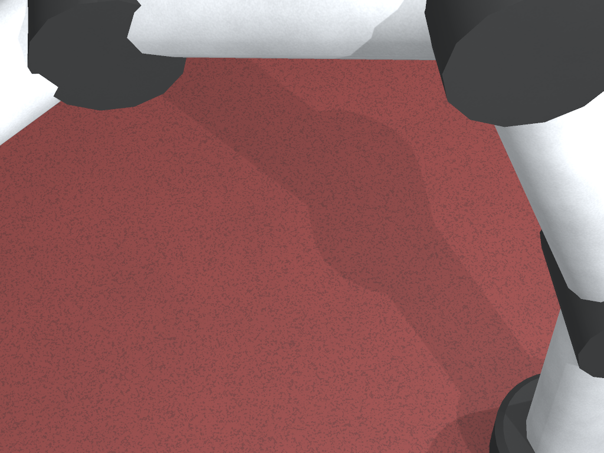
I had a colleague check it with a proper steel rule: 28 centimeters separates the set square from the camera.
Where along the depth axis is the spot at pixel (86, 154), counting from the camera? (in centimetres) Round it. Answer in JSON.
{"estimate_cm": 83}
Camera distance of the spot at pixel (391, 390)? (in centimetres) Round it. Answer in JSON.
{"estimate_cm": 73}
